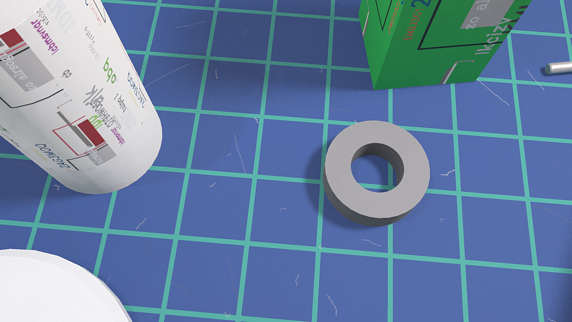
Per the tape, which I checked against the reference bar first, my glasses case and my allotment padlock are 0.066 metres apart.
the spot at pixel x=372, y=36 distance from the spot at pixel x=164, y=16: 0.152 metres.
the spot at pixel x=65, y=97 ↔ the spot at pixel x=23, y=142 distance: 0.043 metres.
